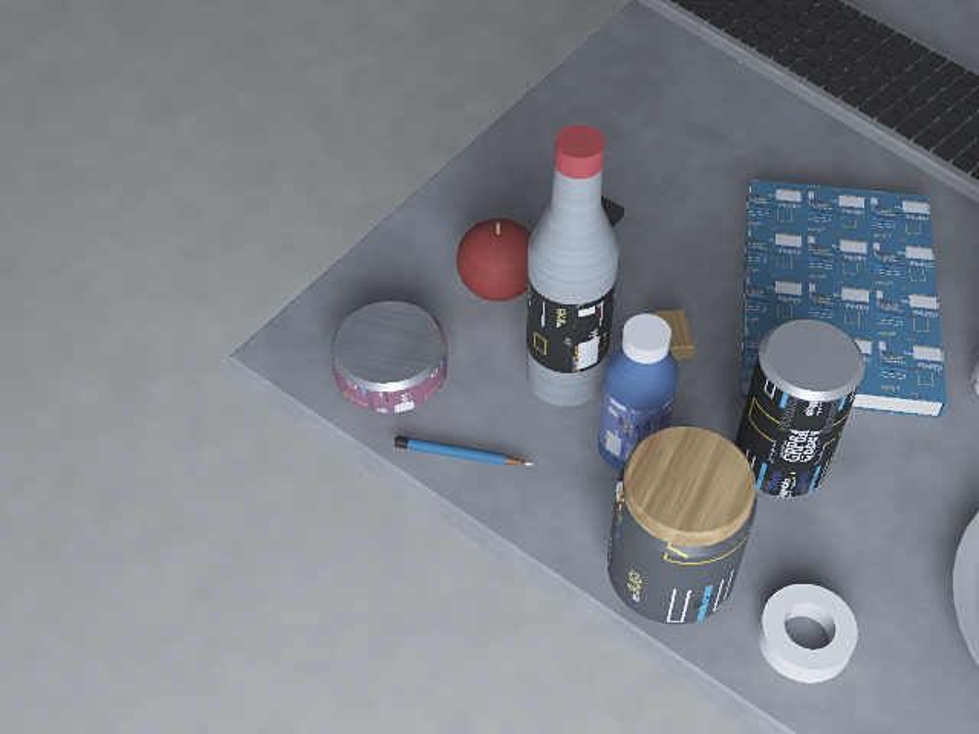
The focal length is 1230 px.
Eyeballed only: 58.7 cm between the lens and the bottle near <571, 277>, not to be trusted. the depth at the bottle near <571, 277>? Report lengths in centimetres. 79.5 cm
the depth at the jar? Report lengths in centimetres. 71.3 cm
